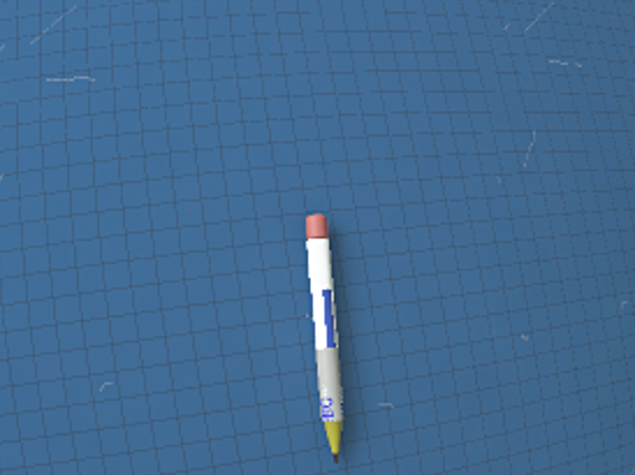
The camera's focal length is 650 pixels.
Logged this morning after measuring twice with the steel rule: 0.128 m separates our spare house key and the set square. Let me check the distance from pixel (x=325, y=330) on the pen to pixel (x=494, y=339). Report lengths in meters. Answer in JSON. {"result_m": 0.09}
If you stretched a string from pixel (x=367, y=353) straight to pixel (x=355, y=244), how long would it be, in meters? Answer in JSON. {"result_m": 0.052}
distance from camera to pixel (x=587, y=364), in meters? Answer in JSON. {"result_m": 0.324}
